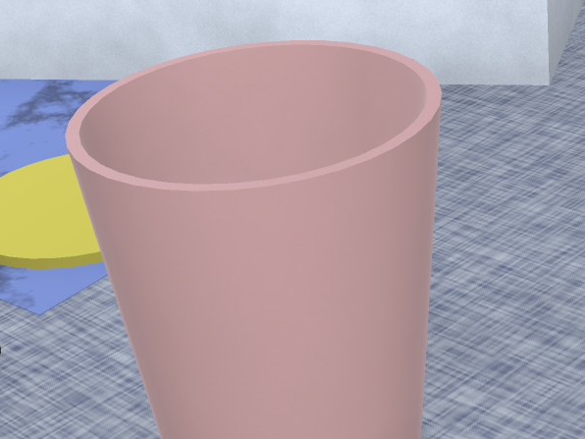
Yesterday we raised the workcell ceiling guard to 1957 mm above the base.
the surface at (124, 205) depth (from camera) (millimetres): 292
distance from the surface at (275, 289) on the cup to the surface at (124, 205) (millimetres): 34
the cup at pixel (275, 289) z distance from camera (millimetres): 292
